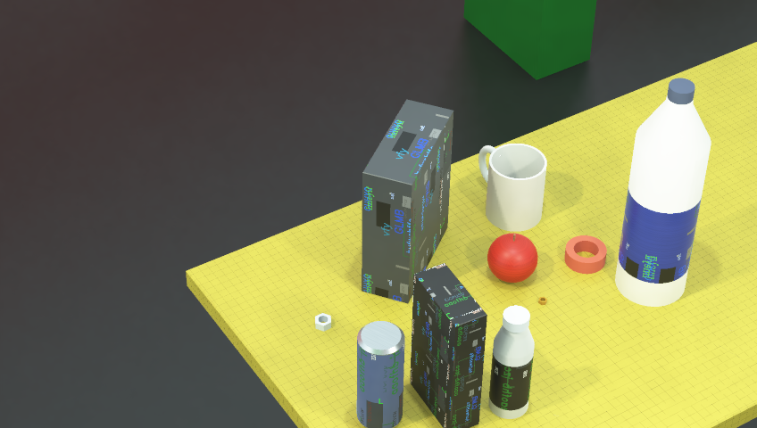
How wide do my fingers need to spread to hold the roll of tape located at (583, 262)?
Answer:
~0.05m
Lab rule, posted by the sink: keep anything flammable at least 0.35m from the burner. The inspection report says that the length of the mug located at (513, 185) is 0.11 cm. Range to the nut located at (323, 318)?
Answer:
~2.07m
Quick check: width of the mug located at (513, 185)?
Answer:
~0.07m
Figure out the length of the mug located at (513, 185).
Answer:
About 0.11m, going by the photo. Is 0.11 cm a typo?
